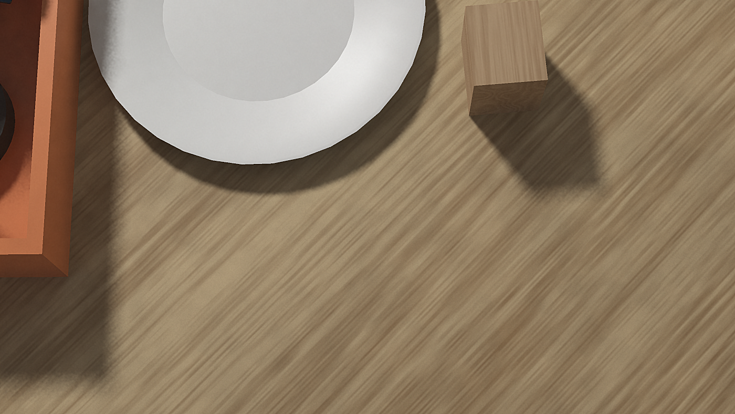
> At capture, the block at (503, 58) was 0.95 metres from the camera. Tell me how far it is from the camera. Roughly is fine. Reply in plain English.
That's 0.95 metres.
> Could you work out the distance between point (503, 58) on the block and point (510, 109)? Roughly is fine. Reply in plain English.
Straight line: 0.06 metres.
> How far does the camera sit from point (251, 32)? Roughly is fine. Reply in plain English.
The camera is 1.03 metres from point (251, 32).
